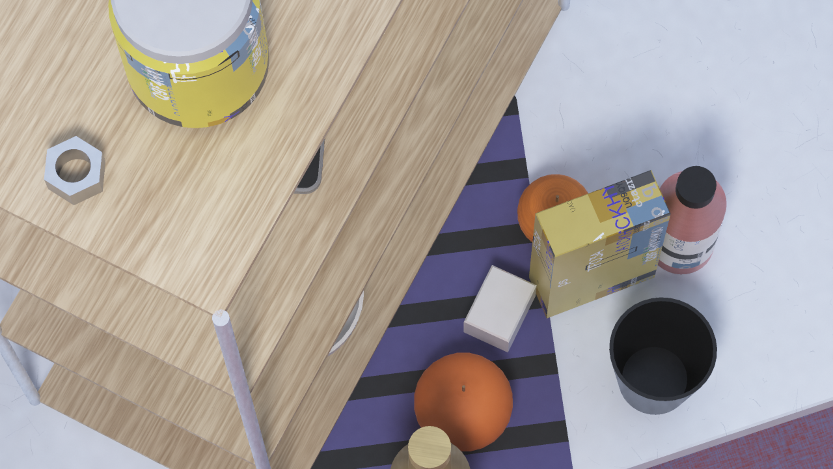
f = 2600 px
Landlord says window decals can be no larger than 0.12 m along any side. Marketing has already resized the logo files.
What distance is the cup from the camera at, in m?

2.07

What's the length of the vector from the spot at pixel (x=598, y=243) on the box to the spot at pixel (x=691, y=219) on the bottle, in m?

0.09

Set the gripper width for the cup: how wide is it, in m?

0.09

